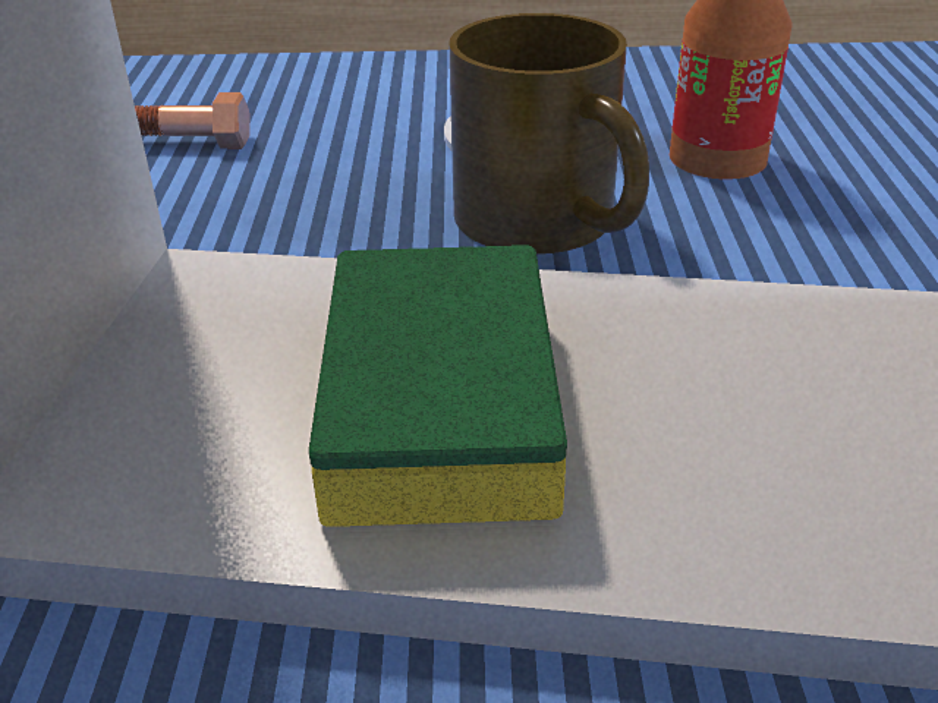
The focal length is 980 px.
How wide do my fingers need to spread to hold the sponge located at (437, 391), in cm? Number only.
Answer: 6.7
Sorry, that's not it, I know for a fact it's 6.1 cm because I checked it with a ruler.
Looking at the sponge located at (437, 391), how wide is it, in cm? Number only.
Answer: 6.1
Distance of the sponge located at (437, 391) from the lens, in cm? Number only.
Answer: 25.1
